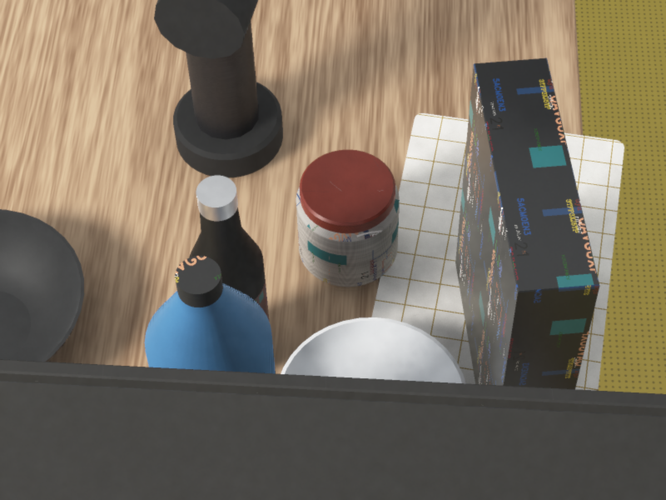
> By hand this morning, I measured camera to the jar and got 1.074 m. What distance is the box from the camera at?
About 0.882 m.
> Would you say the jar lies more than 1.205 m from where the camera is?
No.
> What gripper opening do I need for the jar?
About 0.075 m.
